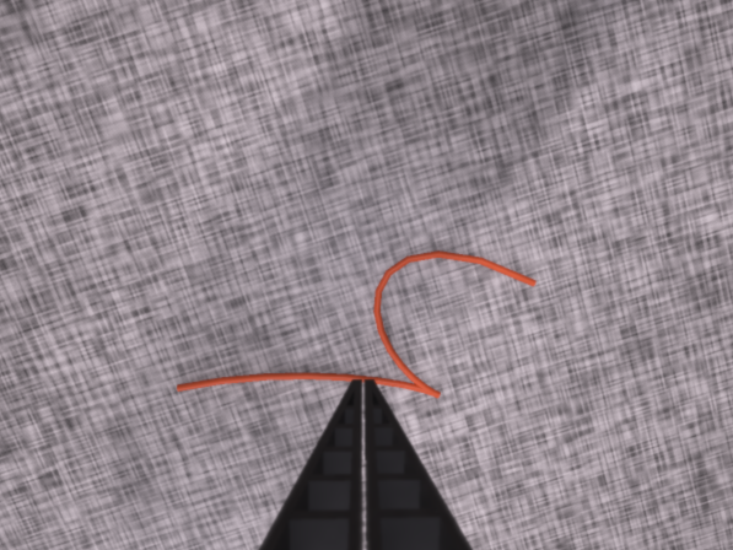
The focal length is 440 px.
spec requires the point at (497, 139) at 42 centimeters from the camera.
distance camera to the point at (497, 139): 27 centimeters
